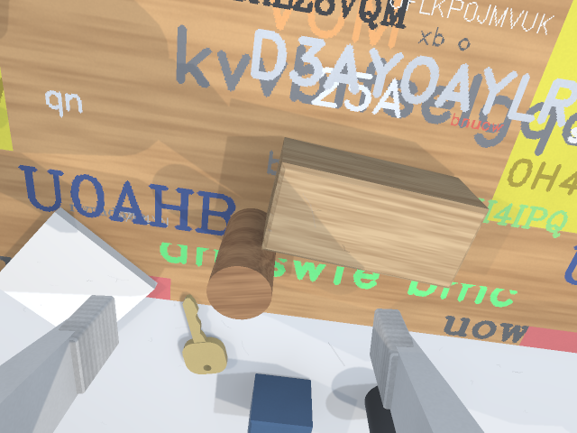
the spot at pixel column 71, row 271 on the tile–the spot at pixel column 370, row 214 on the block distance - 5.2 in
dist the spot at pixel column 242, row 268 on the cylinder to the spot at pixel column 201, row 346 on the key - 3.4 in
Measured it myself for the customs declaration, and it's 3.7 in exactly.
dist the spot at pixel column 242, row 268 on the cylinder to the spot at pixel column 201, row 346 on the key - 3.7 in
